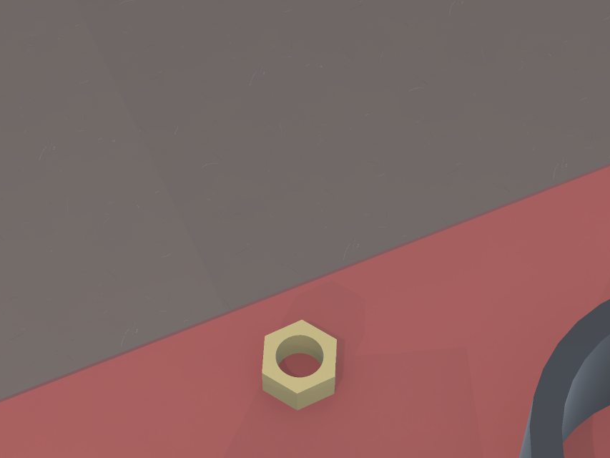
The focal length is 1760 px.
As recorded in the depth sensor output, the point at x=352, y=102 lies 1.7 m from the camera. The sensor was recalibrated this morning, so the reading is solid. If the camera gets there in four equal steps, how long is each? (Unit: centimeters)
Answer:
42.5
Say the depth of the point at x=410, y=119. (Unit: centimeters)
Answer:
168.9
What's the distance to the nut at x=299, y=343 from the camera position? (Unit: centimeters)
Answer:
49.8
